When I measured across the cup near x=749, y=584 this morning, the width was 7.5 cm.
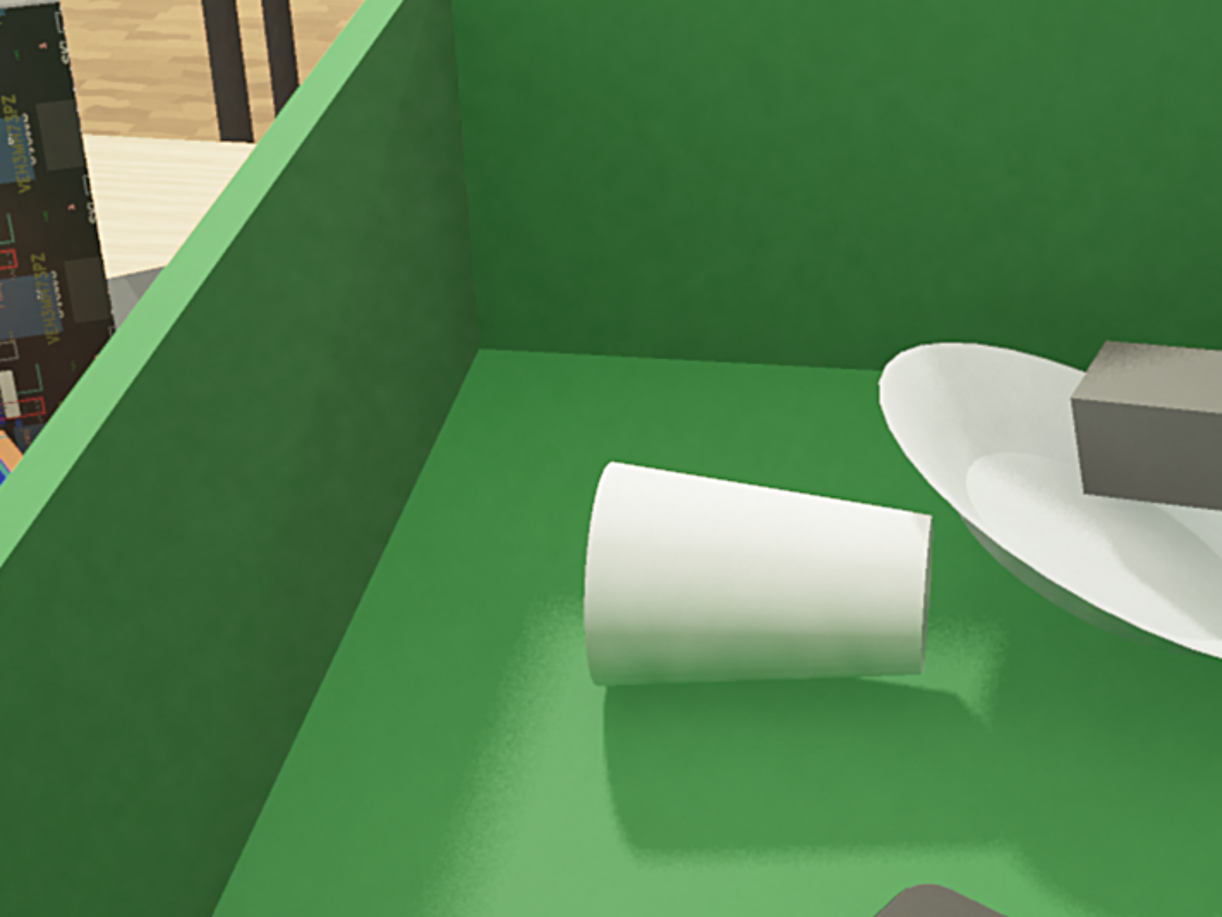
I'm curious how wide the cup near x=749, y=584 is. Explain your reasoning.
Real size = 7.5 cm (as stated)
There's nothing to calculate: the width is 7.5 cm.
